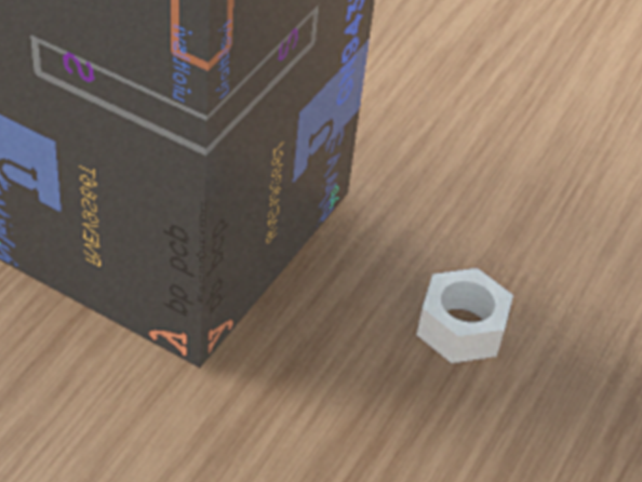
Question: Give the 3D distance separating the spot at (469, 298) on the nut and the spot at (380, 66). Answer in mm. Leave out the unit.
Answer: 92

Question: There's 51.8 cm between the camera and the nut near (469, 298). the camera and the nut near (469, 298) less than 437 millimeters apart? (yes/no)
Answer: No

